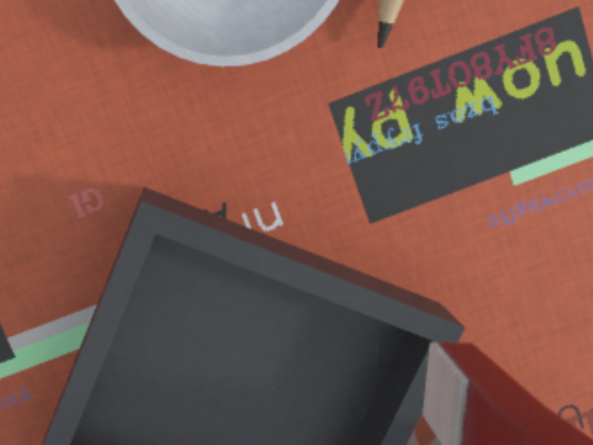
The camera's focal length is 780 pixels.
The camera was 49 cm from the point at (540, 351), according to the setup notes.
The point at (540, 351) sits 49 cm from the camera.
